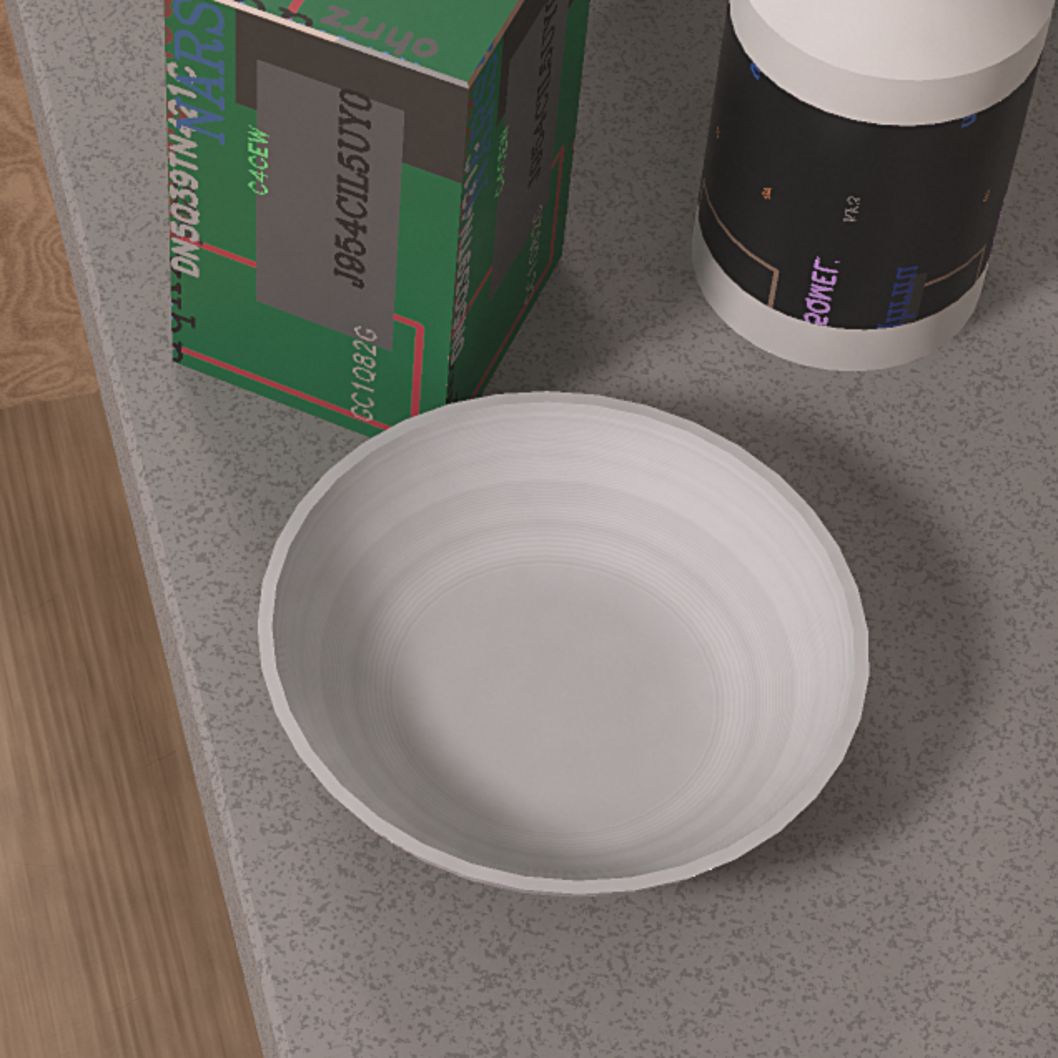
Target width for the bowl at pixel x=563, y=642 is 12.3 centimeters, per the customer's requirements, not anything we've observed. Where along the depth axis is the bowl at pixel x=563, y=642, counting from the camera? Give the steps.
Physical size ≈ 12.5 cm
Edge pixels: (258, 617), (866, 670)
Size in the image = √((866 - 258)² + (670 - 617)²) = 610 px
Focal length ≈ 3470 px
Depth = focal length · physical size / size in the image = 3470 · 12.5 / 610 = 71.1 cm
